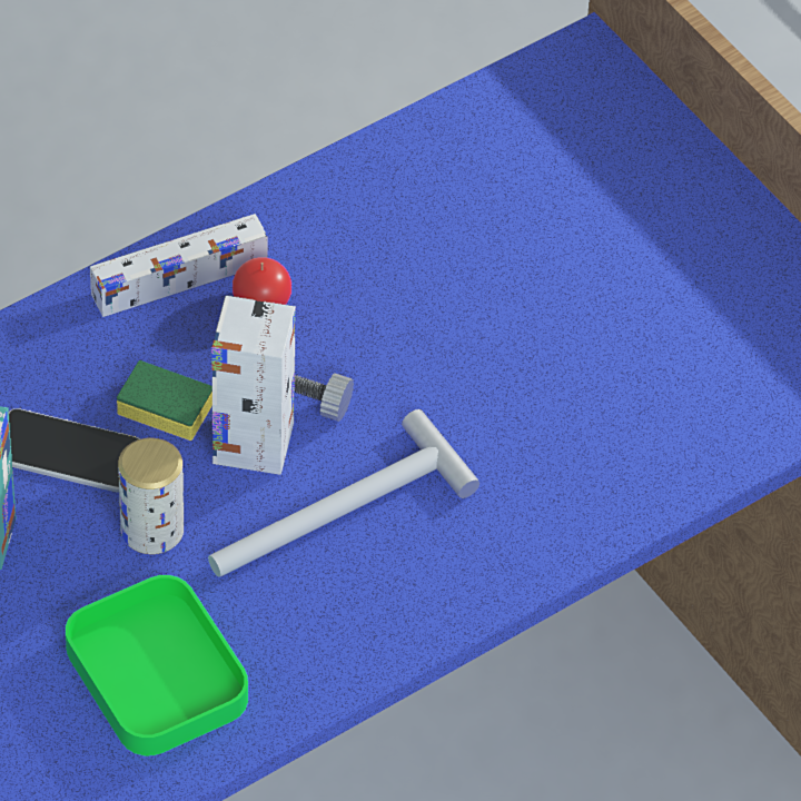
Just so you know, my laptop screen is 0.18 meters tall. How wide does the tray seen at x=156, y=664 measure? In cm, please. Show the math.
Depth: about 424.3 cm
Endpoints: (96, 702), (216, 627)
Span in pixels = sqrt((216 - 96)^2 + (702 - 627)^2) = 142 px
Focal length: about 4170 px
True span = depth * span in pixels / focal length = 424.3 * 142 / 4170 = 14.4 cm
